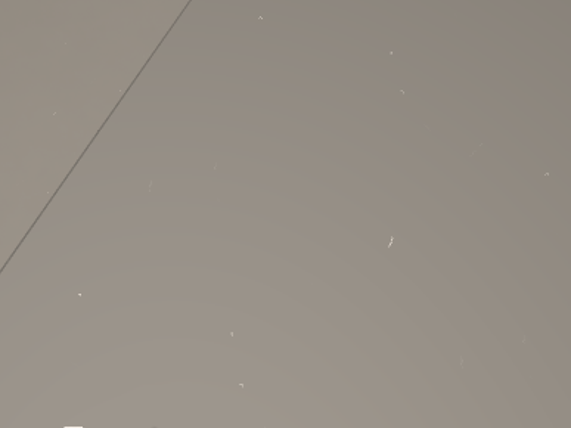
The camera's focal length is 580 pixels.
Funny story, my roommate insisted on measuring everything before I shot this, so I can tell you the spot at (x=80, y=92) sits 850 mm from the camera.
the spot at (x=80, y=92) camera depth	850 mm
